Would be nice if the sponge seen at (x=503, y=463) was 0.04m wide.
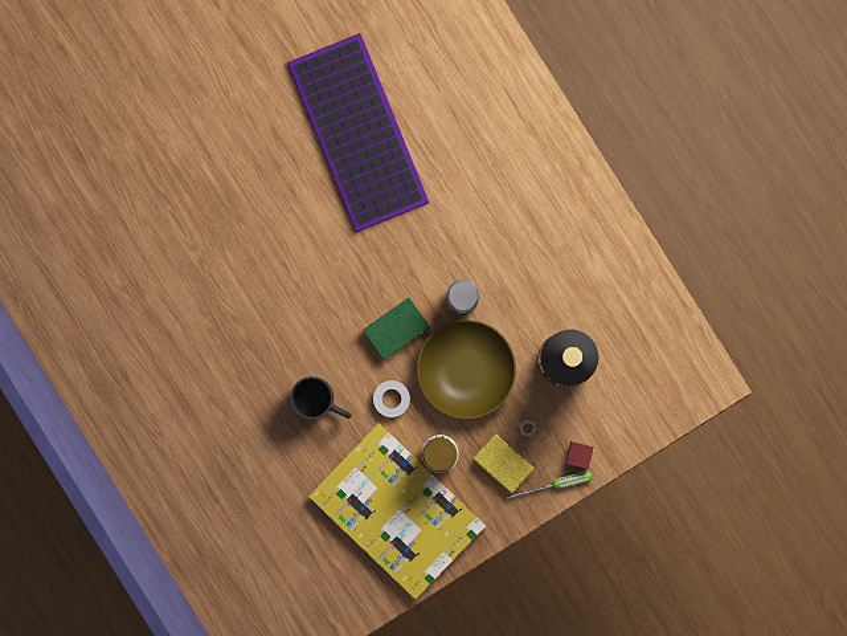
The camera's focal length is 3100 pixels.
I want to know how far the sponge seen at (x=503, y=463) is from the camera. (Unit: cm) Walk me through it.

True size ≈ 5.2 cm
Opposite edges: (493, 475), (514, 451)
Apparent size = sqrt((514 - 493)^2 + (475 - 451)^2) = 32 px
Distance = focal length * true size / apparent size = 3100 * 5.2 / 32 = 503.8 cm
